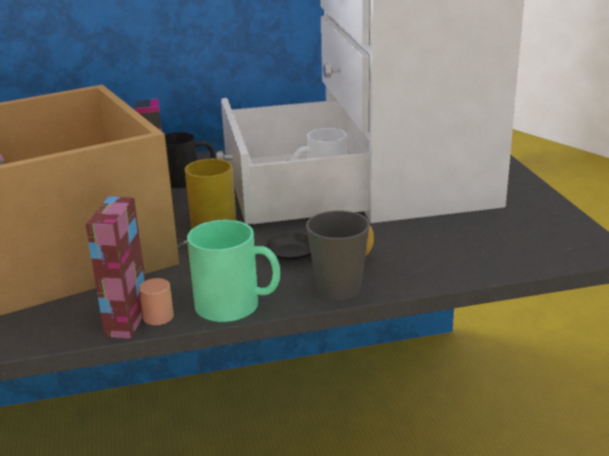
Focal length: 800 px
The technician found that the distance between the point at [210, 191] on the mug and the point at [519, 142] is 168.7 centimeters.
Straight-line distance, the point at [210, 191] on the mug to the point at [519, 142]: 168.7 centimeters.
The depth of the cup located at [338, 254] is 82.4 centimeters.
